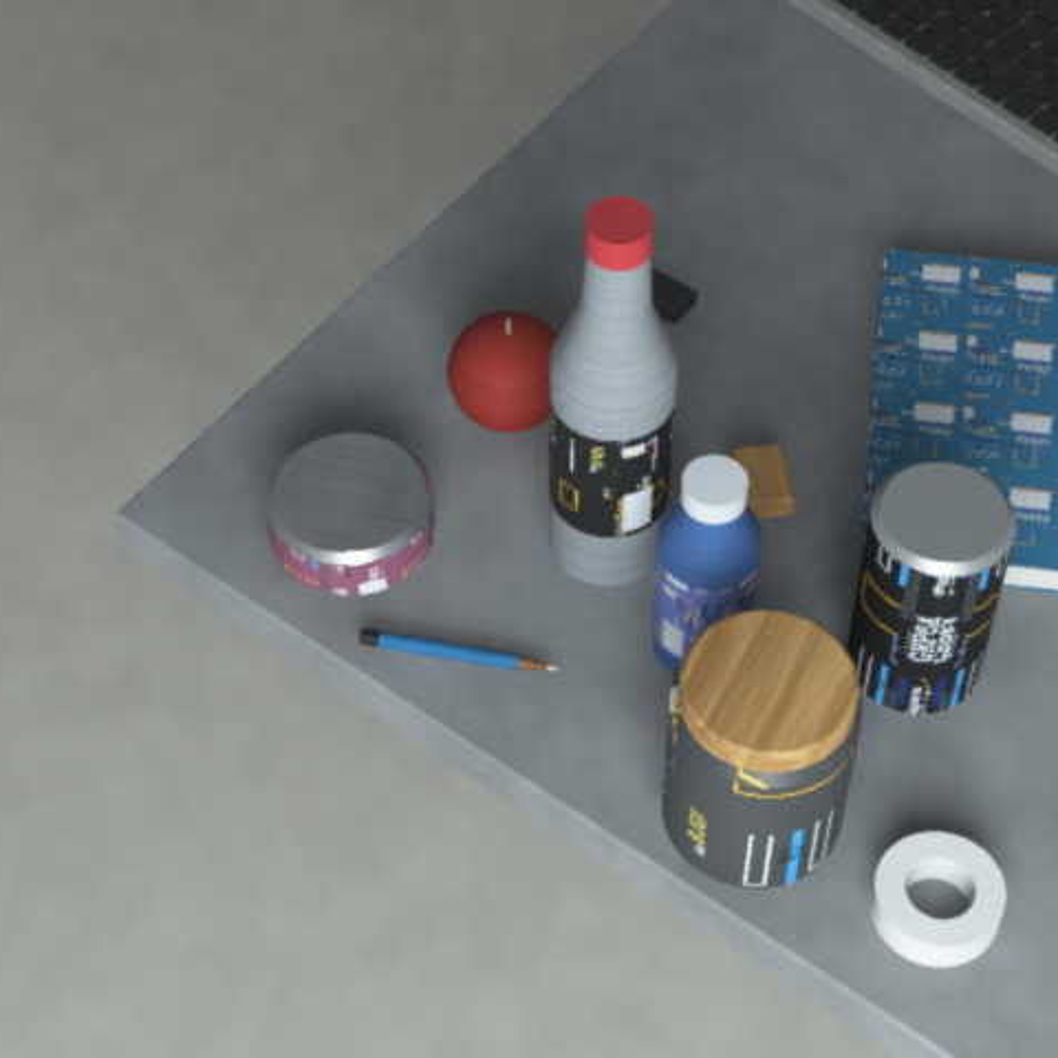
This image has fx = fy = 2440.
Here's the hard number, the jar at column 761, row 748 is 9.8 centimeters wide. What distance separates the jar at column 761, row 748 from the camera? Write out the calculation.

Physical size = 9.8 cm (given)
Edge pixels: (666, 741), (853, 756)
Size in the image = sqrt((853 - 666)^2 + (756 - 741)^2) = 188 px
Distance from the camera = focal length * physical size / size in the image = 2440 * 9.8 / 188 = 127.2 cm
